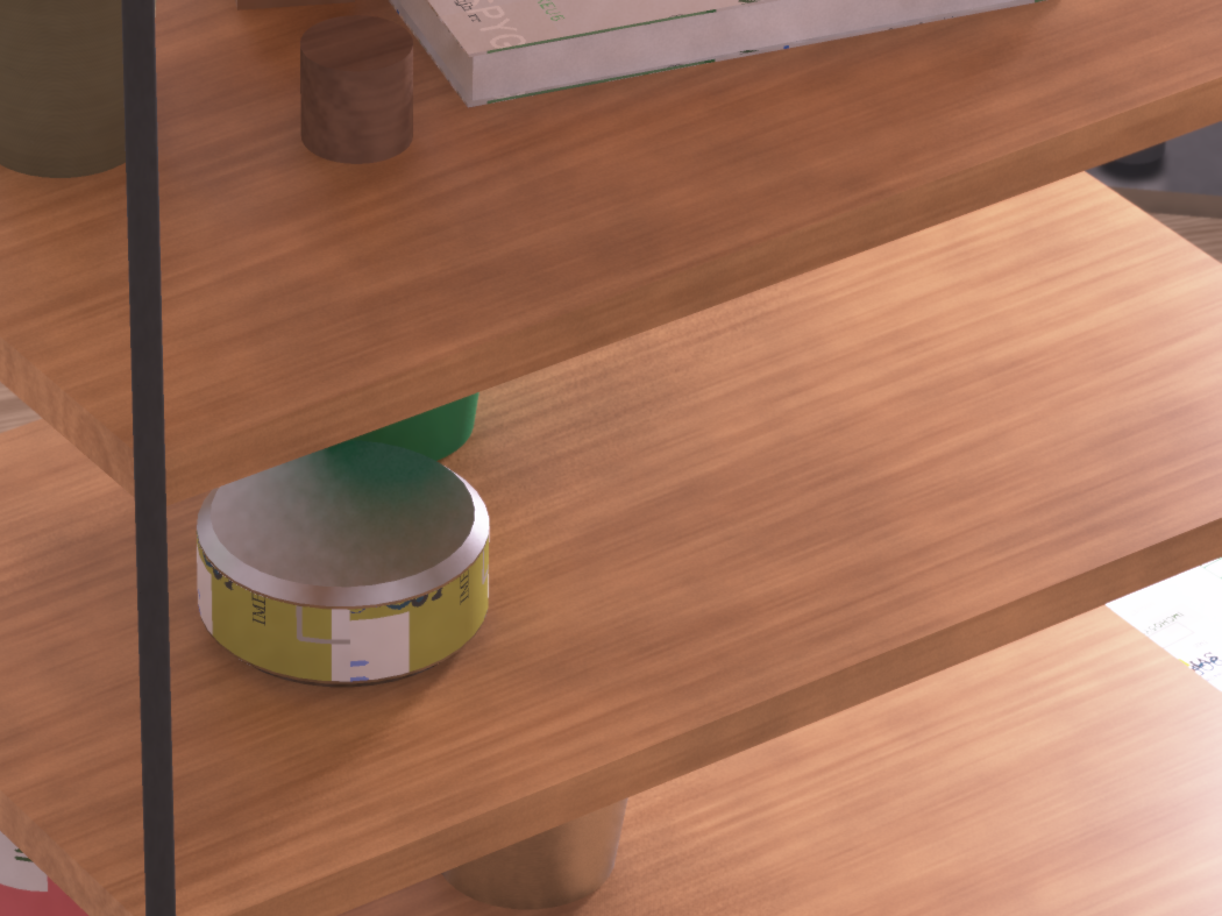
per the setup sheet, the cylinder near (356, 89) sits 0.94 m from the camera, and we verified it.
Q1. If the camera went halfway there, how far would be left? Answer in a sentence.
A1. That comes to 0.47 m.

